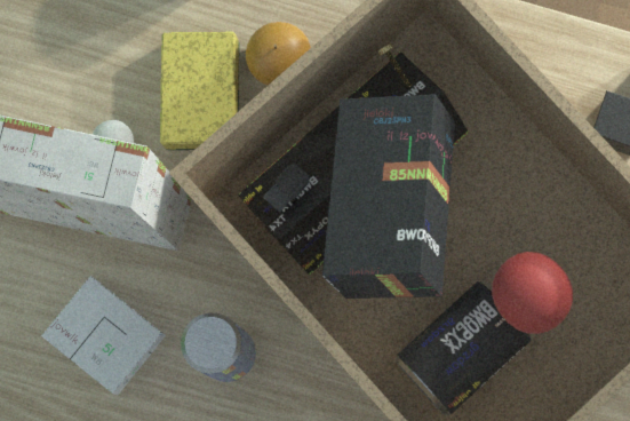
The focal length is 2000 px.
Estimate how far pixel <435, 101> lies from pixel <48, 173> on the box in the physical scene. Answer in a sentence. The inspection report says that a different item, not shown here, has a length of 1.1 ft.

My estimate is 1.1 ft.

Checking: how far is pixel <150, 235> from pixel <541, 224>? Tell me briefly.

Looks like 1.2 ft.

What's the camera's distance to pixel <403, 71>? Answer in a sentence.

It's about 6 ft away.

